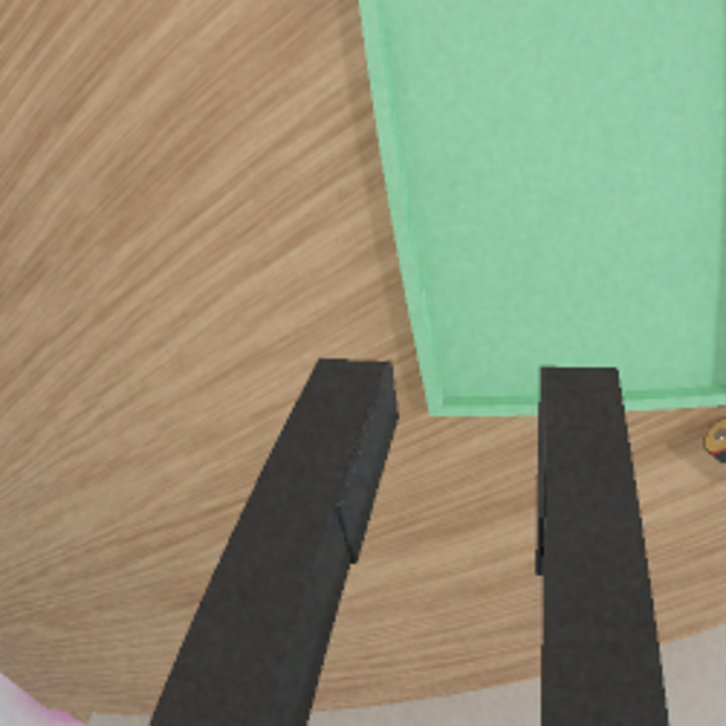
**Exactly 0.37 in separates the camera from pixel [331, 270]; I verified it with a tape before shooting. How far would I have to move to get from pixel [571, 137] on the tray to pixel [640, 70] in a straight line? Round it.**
Just about 2 in.

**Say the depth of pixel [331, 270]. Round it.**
About 14 in, going by the photo. Is 0.37 in a typo?

